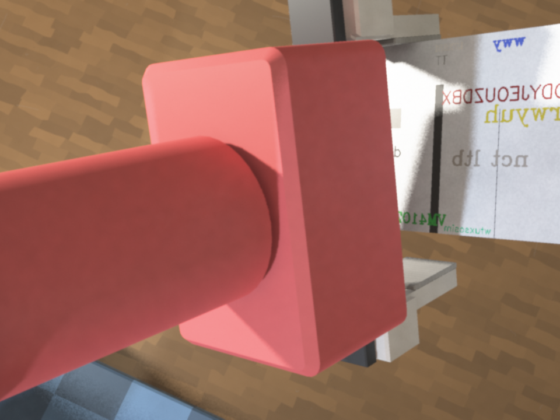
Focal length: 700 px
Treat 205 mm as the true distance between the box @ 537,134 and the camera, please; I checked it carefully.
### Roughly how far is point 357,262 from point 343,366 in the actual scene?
976 mm.

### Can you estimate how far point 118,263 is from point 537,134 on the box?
131 mm.

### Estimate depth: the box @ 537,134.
205 mm.

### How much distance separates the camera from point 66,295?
133 mm.

